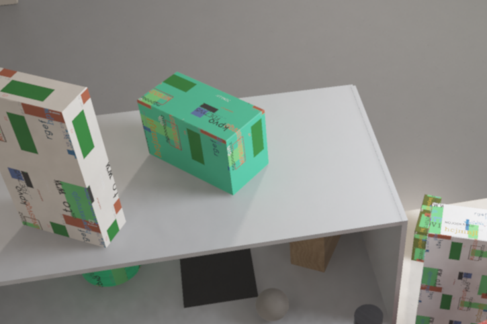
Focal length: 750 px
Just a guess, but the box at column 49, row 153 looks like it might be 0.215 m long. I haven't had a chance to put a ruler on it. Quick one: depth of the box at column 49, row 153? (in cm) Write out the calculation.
Actual span ≈ 17.7 cm
Opposite edges: (18, 72), (93, 243)
Apparent span = √((93 − 18)² + (243 − 72)²) = 187 px
Depth = focal length × actual span ÷ apparent span = 750 × 17.7 ÷ 187 = 71.0 cm
